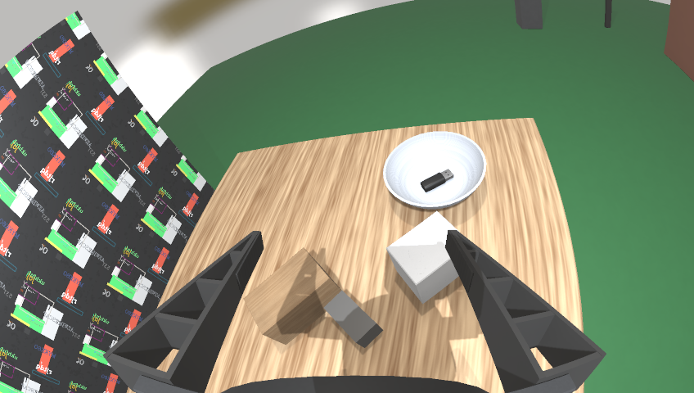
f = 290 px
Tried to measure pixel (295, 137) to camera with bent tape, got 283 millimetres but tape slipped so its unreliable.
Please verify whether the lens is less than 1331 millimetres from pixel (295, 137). nope
